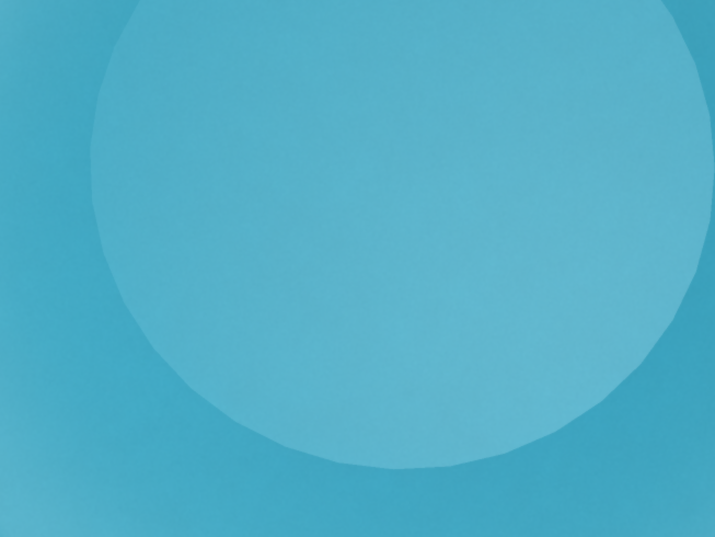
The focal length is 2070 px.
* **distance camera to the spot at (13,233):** 33.8cm
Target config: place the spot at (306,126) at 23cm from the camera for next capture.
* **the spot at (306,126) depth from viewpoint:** 34.9cm
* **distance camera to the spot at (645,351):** 34.2cm
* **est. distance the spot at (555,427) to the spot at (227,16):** 8.9cm
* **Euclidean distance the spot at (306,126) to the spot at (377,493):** 6.3cm
